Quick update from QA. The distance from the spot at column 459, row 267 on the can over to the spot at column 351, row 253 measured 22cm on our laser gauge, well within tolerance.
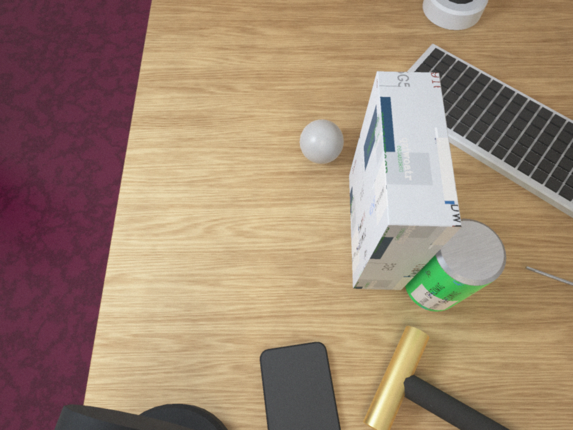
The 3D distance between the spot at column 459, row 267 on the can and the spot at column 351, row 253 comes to 22cm.
